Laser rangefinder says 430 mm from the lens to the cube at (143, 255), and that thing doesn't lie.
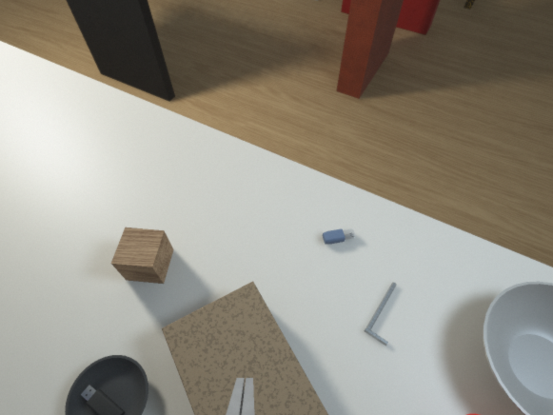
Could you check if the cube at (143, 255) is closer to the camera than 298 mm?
No.

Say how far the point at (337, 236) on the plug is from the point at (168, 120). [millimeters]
368

